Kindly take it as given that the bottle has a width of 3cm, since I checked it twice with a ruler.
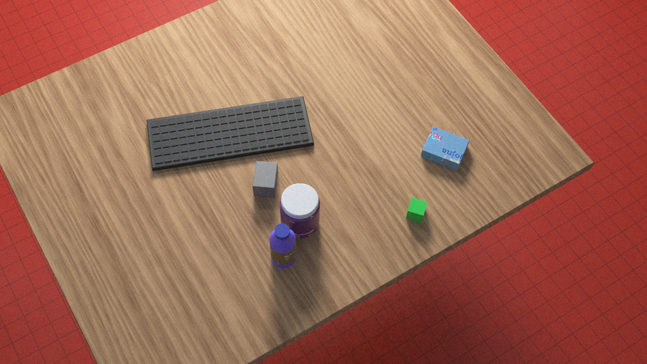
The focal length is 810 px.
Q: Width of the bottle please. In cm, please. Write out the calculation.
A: Actual size ≈ 3.0 cm (from the question)
Answer: 3.0 cm
